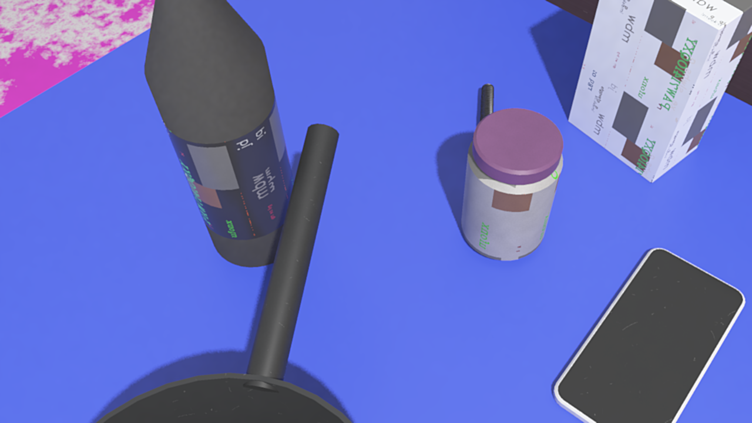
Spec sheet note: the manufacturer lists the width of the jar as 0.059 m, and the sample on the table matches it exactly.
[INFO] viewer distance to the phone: 0.468 m.
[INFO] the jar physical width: 0.059 m.
